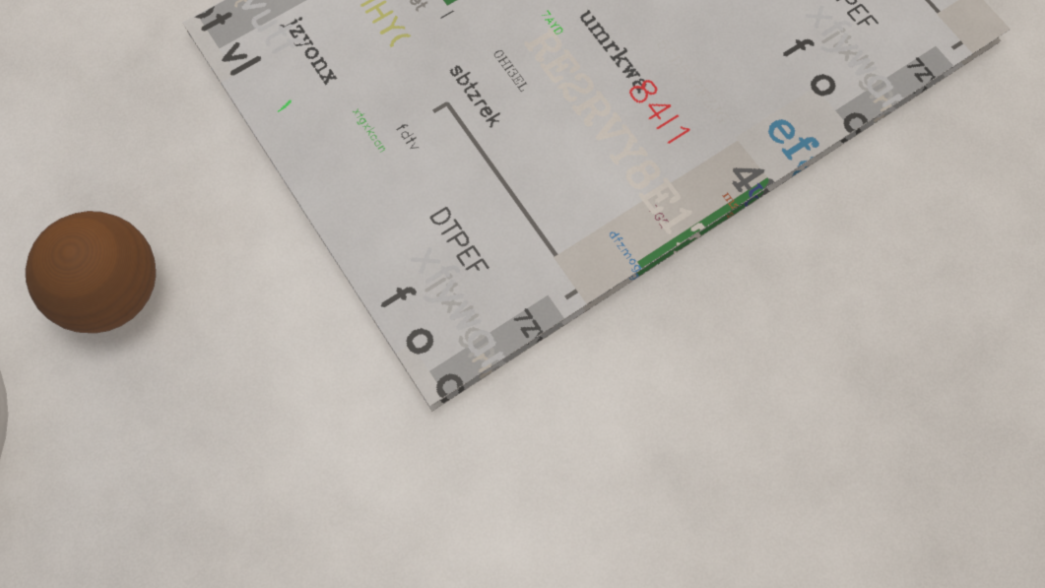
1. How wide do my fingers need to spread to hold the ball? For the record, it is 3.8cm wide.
3.8cm.
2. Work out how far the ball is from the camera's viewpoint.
35.3cm.
